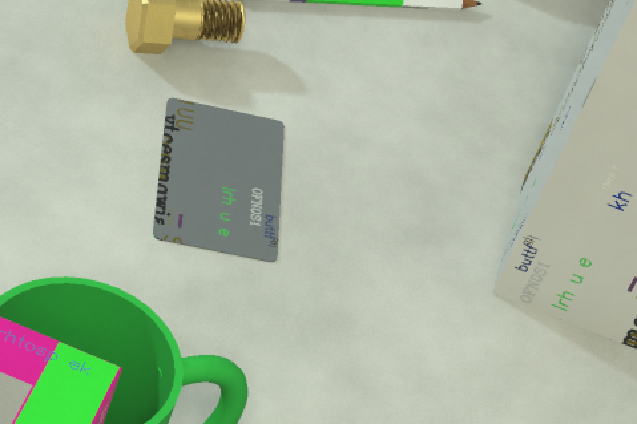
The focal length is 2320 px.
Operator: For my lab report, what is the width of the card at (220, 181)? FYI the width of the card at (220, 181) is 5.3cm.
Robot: 5.3cm
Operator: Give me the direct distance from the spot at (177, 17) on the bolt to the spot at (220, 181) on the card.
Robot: approximately 8.3cm
